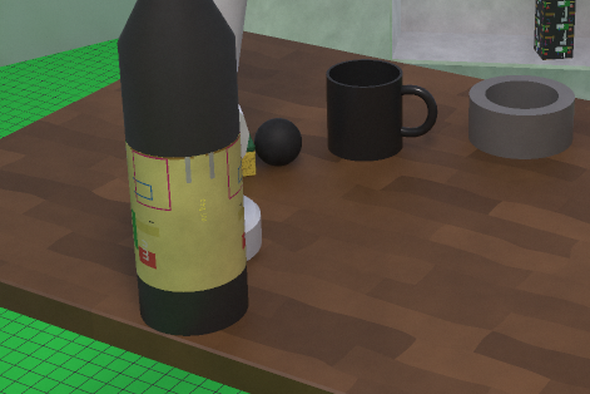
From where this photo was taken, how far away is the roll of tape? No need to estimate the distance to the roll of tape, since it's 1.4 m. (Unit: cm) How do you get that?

Depth ≈ 140.0 cm (your figure)
There's nothing to calculate: the depth is 140.0 cm.
